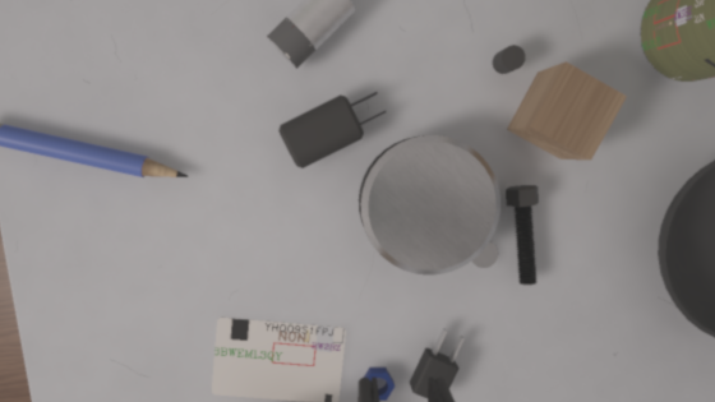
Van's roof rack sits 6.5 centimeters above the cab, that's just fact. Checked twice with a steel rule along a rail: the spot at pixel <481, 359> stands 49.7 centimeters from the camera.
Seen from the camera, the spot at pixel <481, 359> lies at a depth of 49.7 centimeters.
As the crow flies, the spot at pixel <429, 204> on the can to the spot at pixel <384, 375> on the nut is 16.7 centimeters.
